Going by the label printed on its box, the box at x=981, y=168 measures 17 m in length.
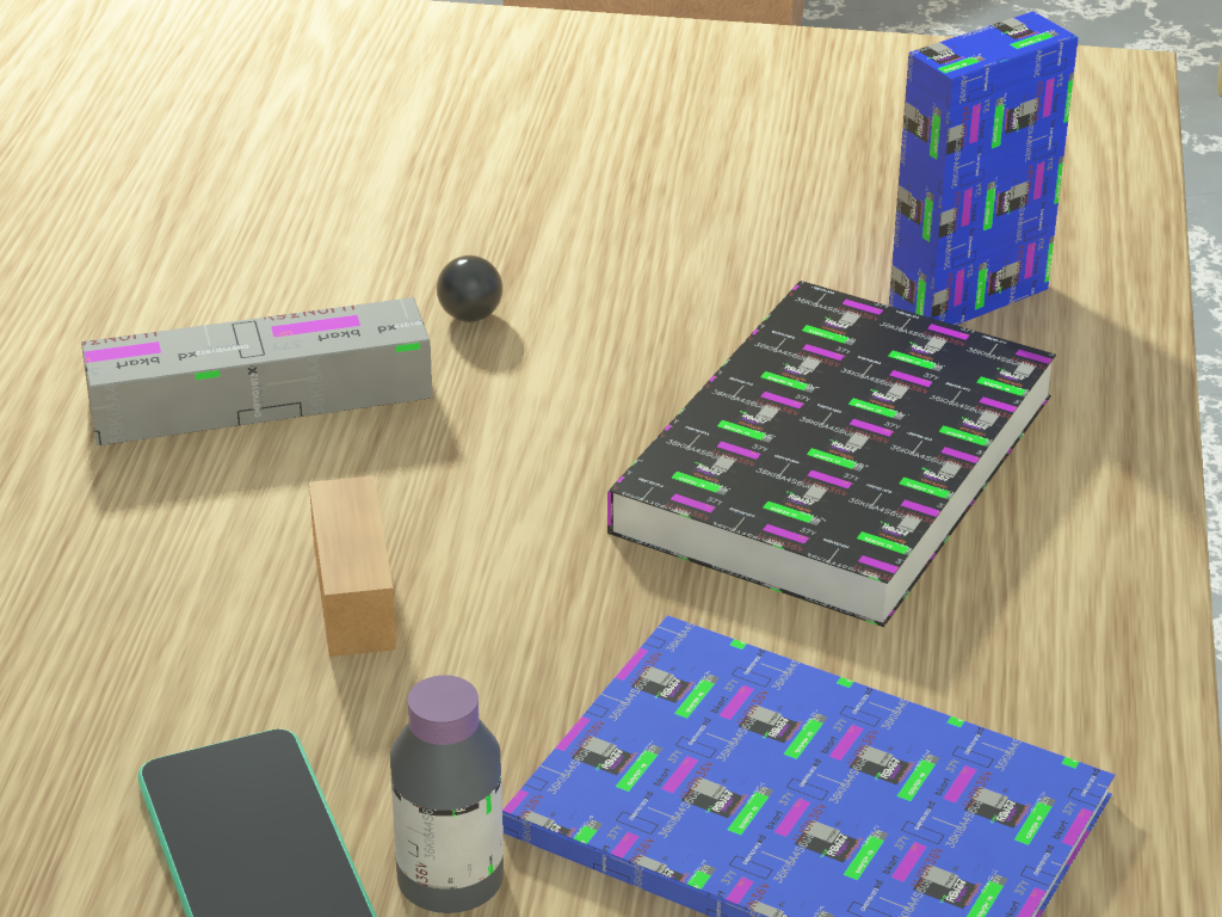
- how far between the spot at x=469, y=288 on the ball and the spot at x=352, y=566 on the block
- 27.1cm
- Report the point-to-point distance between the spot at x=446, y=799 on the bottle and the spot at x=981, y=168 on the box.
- About 55.1cm.
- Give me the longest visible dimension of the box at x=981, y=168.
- I think there's been a mix-up: it looks like 17.4cm, not 17 m.
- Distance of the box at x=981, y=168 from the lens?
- Depth: 150.8cm.
